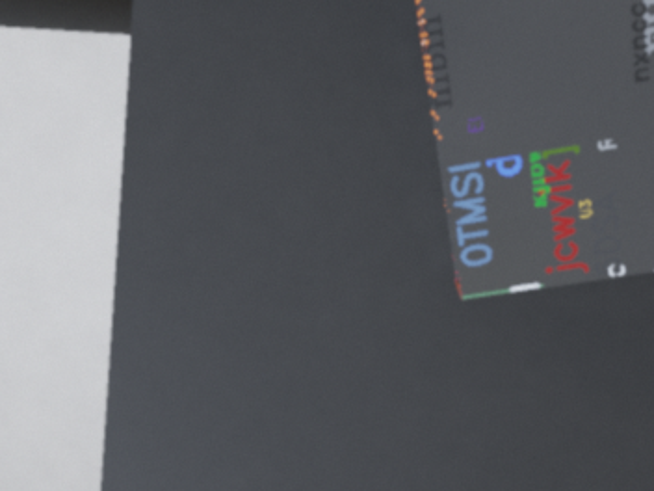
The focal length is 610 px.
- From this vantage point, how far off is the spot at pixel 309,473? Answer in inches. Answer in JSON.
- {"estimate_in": 8.2}
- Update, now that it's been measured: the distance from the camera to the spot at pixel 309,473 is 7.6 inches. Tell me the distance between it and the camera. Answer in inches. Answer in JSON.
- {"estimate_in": 7.6}
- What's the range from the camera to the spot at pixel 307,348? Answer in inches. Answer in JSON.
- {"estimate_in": 7.1}
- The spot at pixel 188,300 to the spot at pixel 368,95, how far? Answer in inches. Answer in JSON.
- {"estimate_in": 3}
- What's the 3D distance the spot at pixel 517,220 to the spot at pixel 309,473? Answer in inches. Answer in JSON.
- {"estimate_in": 4}
